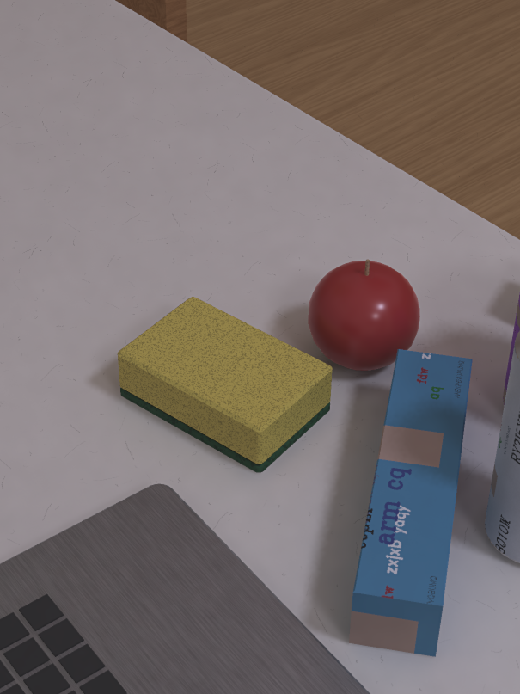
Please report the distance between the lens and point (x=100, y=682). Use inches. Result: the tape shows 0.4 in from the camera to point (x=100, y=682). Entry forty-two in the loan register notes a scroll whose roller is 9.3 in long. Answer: About 25.4 in, going by the photo. Is 0.4 in a typo?
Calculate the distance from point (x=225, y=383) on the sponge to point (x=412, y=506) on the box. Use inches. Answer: 5.5 in
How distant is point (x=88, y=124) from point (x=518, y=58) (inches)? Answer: 72.3 in
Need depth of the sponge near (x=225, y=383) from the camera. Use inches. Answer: 30.4 in
